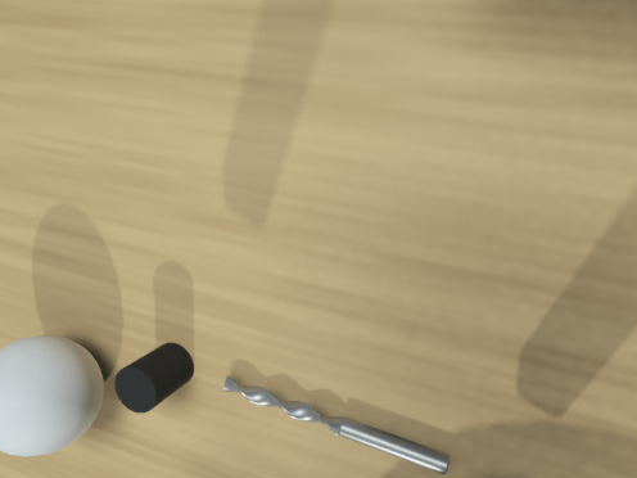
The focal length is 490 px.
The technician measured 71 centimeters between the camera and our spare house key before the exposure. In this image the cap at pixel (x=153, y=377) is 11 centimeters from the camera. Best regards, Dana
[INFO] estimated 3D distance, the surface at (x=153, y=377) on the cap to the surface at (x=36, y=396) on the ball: 2.7 centimeters
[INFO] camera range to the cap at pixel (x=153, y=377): 11 centimeters
